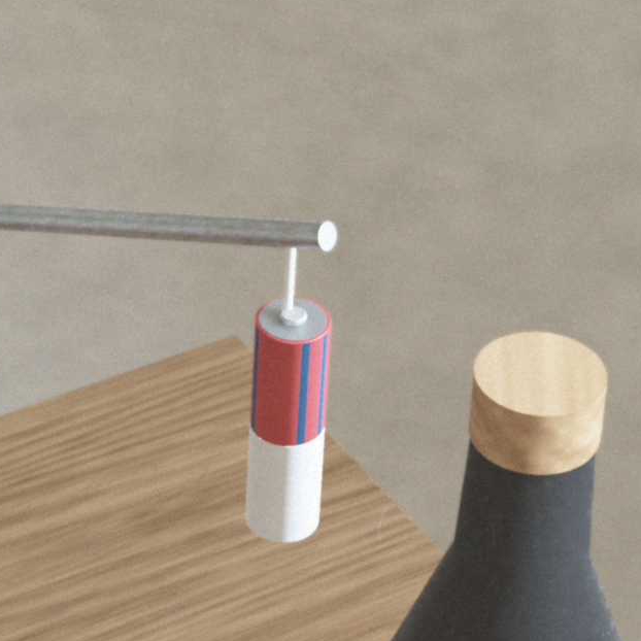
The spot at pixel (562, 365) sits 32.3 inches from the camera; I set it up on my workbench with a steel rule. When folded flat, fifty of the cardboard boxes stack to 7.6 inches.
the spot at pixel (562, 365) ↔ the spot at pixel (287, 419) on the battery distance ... 5.6 inches
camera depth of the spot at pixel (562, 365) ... 32.3 inches
